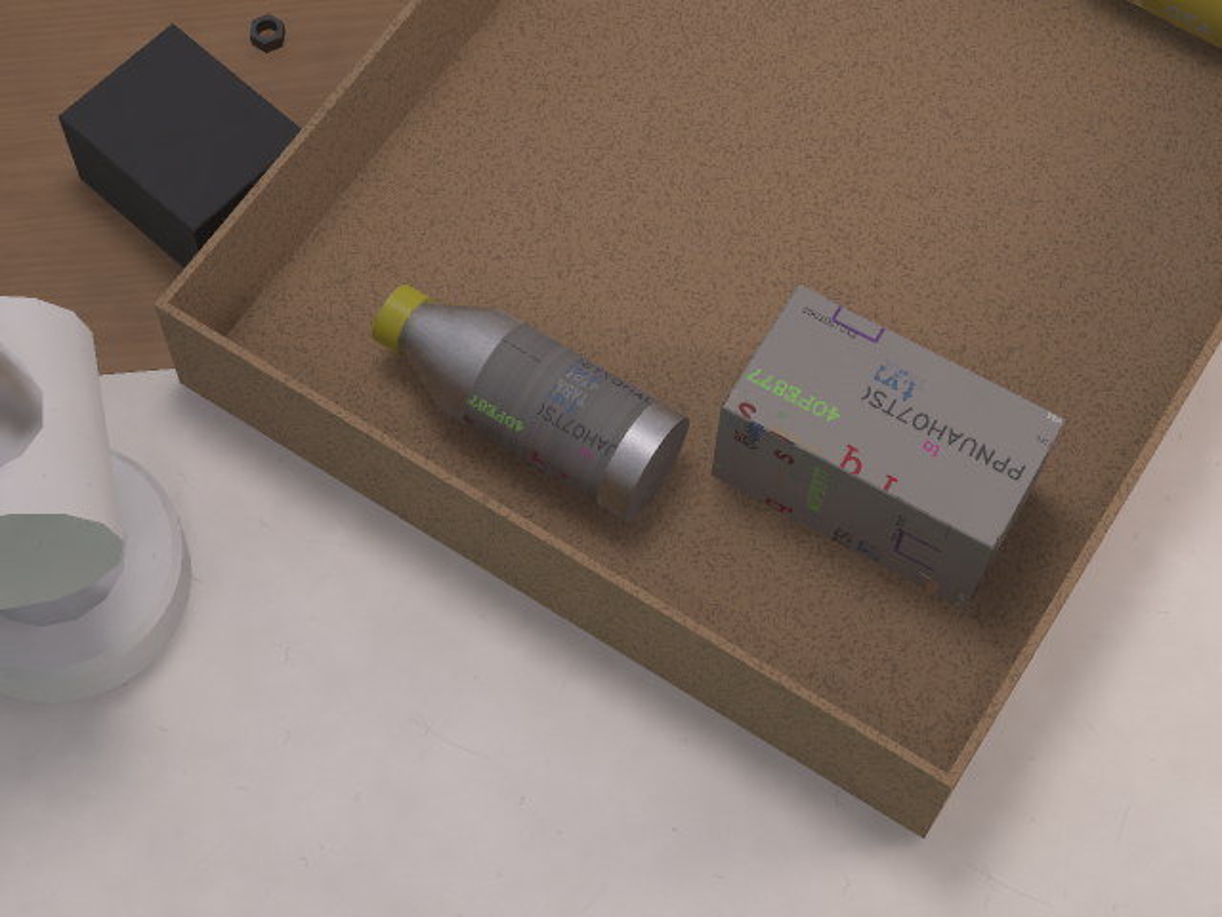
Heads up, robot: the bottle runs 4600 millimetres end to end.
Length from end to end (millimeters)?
I think there's been a mix-up: it looks like 150 millimetres, not 4600 millimetres.

